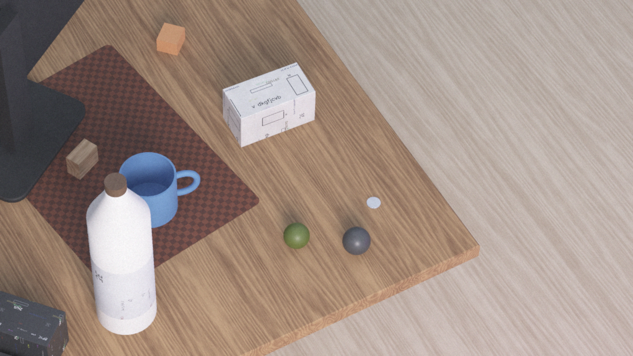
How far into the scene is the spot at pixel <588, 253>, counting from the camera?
410 centimeters.
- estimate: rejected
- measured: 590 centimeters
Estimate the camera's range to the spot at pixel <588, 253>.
590 centimeters.
